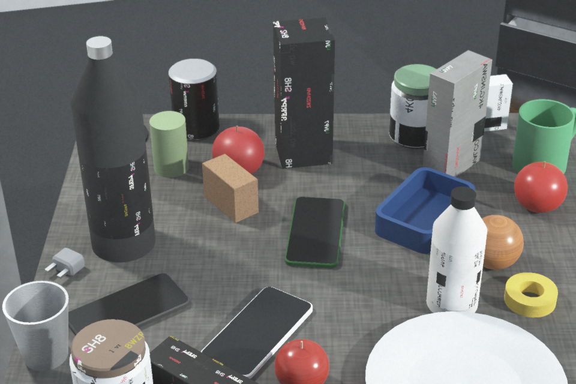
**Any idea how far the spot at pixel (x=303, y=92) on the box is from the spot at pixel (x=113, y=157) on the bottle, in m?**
0.33

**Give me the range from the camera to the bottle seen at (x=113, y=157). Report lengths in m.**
1.36

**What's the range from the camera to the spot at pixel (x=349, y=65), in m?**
3.8

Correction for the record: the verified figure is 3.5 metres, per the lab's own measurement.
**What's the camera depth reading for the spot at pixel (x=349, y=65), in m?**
3.5

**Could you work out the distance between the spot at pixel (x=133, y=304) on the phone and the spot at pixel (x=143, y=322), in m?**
0.03

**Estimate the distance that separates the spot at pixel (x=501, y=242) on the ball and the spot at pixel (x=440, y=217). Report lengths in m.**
0.12

